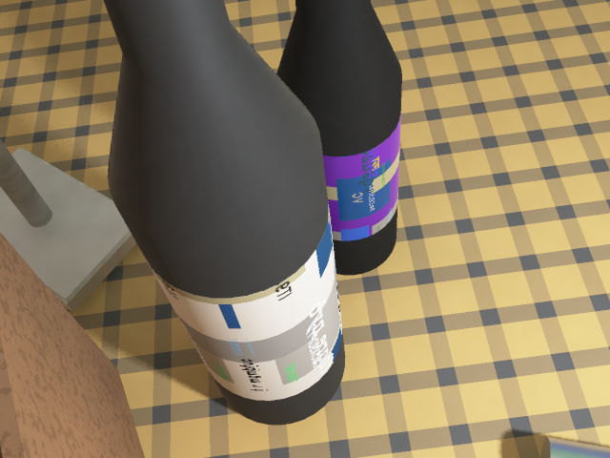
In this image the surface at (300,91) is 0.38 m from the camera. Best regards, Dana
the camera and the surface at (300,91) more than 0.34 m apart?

Yes.

